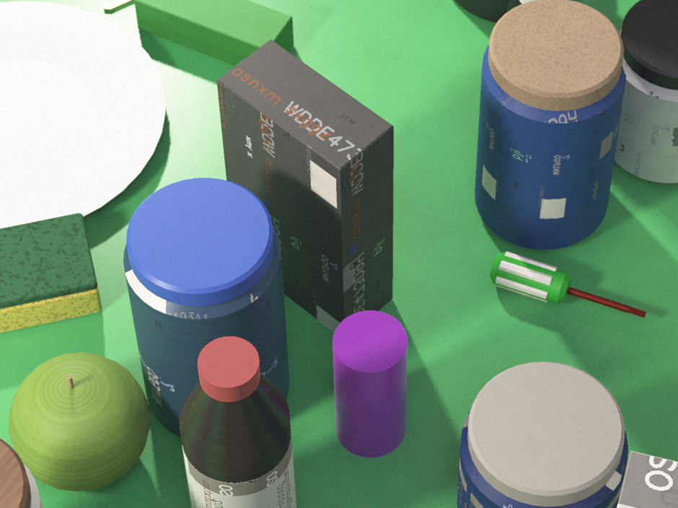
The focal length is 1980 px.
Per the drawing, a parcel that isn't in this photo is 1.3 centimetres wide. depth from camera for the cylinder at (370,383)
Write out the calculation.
True span ~ 4.0 cm
Edges: (334, 384), (406, 384)
Span in pixels = 406 - 334 = 72 px
Distance from the camera = focal length * true span / span in pixels = 1980 * 4.0 / 72 = 110.0 cm
